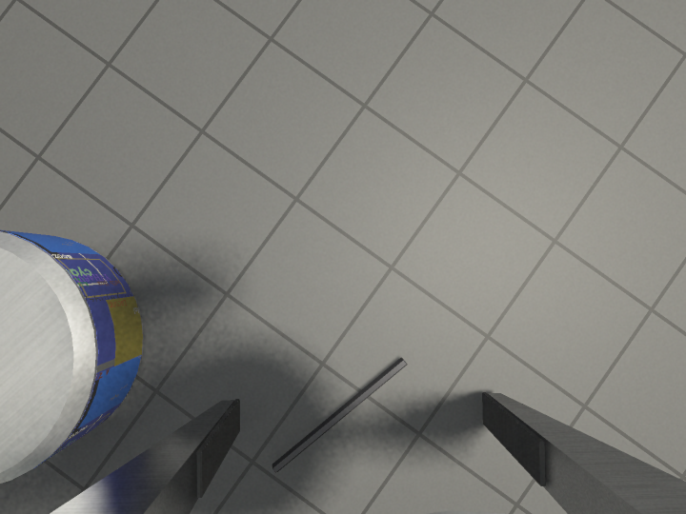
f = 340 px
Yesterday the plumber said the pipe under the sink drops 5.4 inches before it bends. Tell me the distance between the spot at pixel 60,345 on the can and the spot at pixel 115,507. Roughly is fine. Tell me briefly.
I get 2 inches.
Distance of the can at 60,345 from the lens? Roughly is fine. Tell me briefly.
I'd estimate 4 inches.
